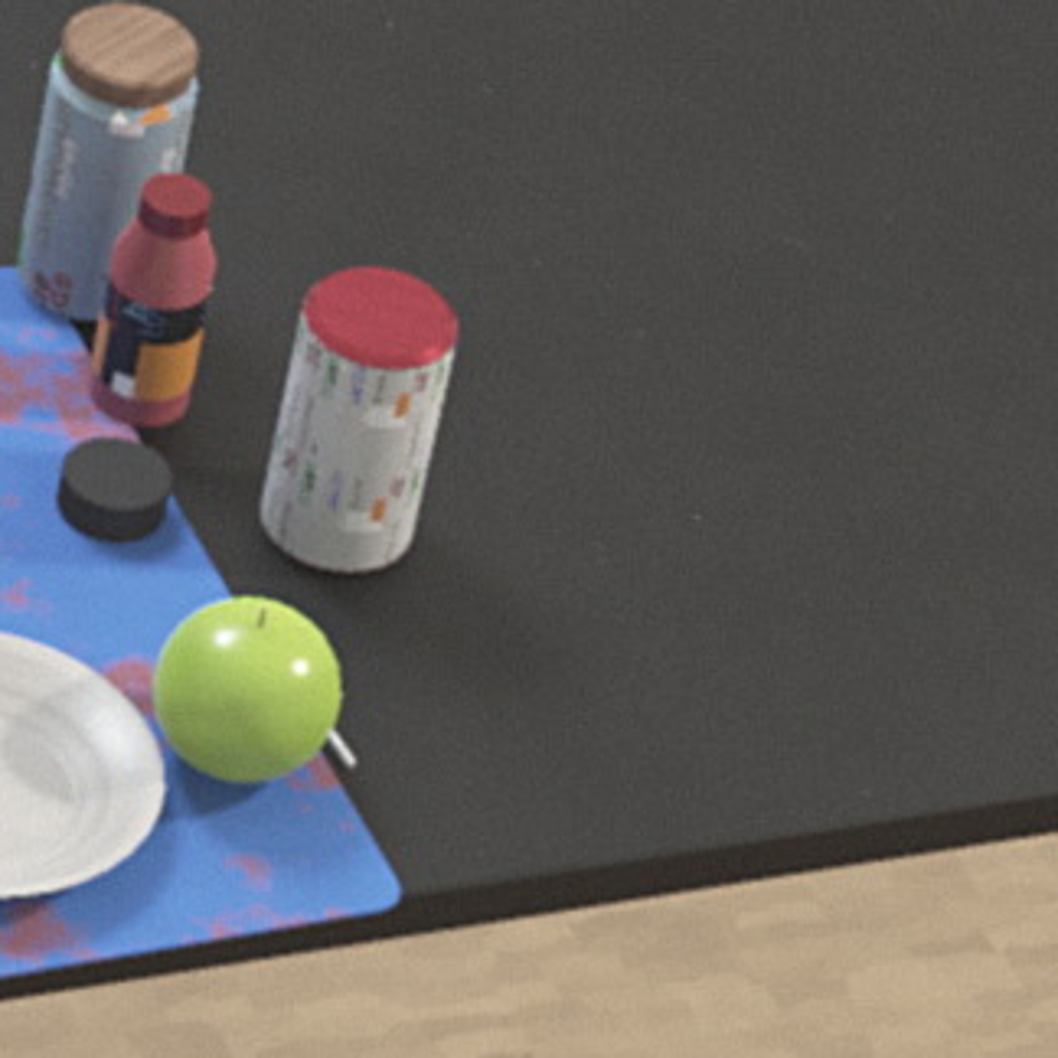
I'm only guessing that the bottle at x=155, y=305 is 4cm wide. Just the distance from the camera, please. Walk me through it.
Physical span ≈ 4.4 cm
Endpoints: (106, 289), (205, 309)
Span in the image = √((205 − 106)² + (309 − 289)²) = 101 px
Focal length ≈ 7650 px
Depth = focal length × physical span / span in the image = 7650 × 4.4 / 101 = 333.3 cm
